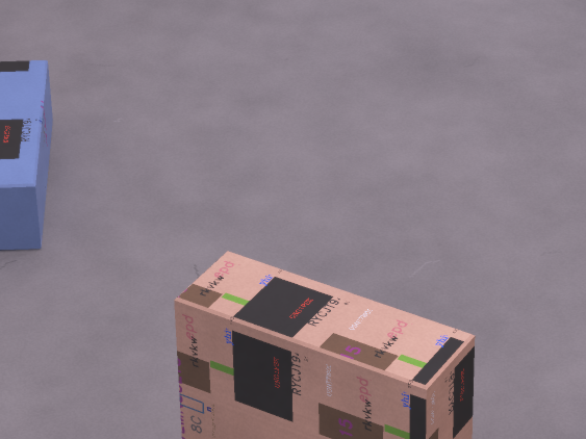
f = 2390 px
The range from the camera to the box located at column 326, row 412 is 68 centimetres.
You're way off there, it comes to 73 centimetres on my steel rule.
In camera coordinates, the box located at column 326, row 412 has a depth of 73 centimetres.
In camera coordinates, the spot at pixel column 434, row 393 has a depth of 71 centimetres.
